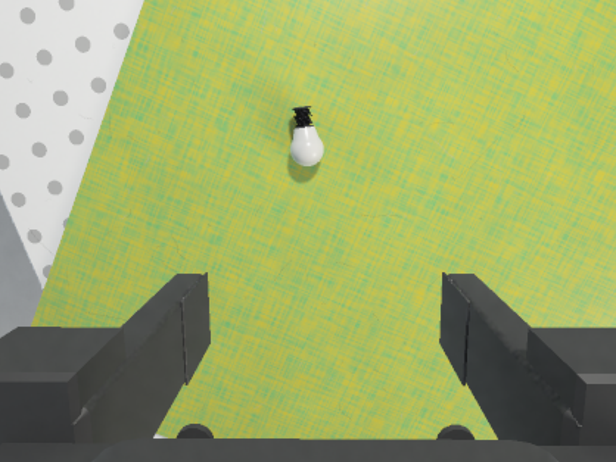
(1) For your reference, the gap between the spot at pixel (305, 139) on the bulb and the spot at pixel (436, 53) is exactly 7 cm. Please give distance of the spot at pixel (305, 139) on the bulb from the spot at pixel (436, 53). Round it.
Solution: 7 cm.
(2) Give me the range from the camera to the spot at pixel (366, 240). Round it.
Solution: 25 cm.
